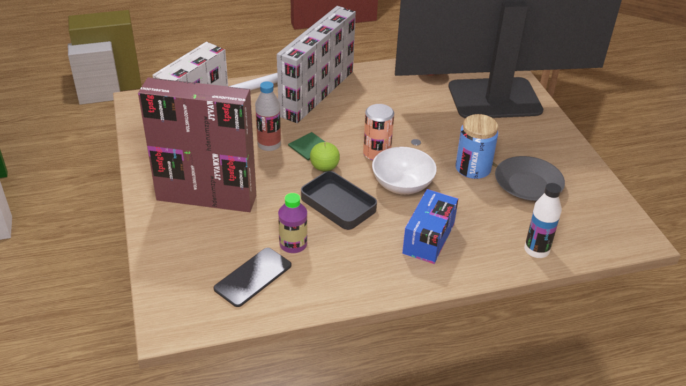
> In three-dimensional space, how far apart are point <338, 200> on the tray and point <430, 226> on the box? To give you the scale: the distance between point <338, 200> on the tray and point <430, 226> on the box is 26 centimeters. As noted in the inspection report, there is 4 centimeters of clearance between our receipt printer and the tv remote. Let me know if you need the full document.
26 centimeters
